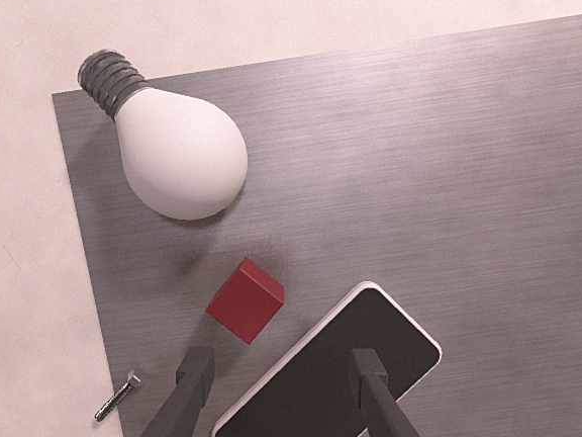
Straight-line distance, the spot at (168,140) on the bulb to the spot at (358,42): 126 millimetres.
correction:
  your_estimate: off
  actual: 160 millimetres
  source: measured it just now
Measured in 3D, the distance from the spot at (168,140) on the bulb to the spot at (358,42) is 160 millimetres.
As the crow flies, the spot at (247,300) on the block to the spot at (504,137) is 222 millimetres.
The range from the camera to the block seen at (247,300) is 217 millimetres.
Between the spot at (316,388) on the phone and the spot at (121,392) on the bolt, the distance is 152 millimetres.
